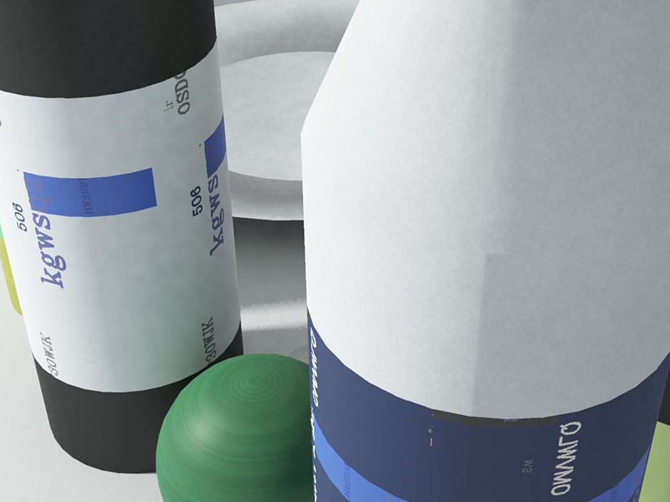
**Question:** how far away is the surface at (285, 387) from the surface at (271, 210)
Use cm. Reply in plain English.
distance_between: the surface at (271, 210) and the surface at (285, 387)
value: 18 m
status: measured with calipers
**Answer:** That 18 m doesn't fit this picture. I'd estimate 18.1cm.

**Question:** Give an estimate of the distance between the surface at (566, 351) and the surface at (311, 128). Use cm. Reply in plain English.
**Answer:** Around 6cm, point to point.

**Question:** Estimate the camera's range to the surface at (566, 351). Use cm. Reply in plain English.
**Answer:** I'd estimate 17.6cm.

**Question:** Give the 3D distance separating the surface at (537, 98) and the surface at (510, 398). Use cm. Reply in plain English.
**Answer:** About 5.4cm.

